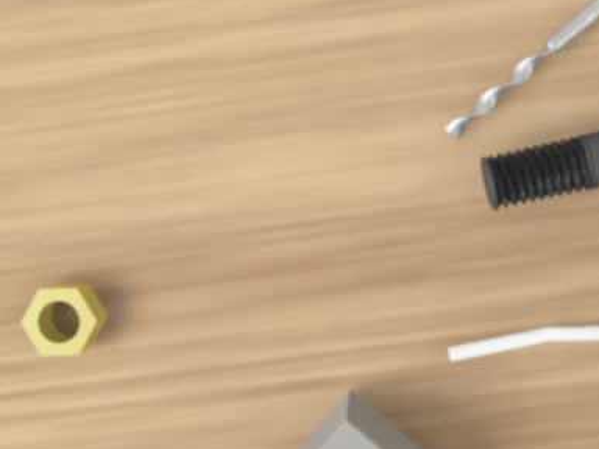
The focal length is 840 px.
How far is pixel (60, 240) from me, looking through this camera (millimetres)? About 256 mm.
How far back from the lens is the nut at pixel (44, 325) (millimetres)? About 252 mm.
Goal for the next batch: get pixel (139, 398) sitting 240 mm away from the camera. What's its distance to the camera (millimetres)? About 257 mm.
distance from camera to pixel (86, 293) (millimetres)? About 250 mm.
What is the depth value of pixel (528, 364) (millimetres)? About 245 mm.
